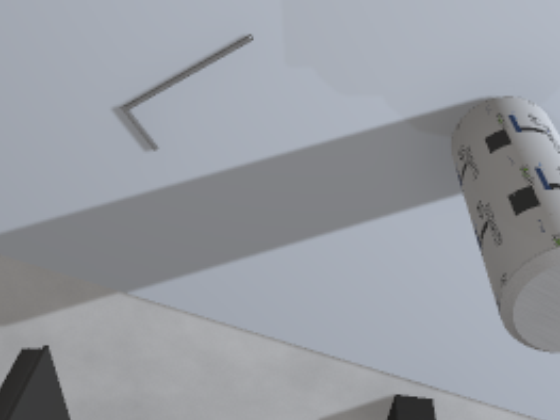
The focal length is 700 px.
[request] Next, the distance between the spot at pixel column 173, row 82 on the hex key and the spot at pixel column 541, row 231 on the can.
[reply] about 19.6 centimetres
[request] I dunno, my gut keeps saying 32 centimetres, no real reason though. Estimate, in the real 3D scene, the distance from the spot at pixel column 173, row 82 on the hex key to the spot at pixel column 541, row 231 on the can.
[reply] about 19.6 centimetres
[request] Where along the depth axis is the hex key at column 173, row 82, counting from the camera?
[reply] about 35.5 centimetres
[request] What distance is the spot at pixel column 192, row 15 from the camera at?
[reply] about 33.8 centimetres
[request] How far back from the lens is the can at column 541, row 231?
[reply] about 25.3 centimetres
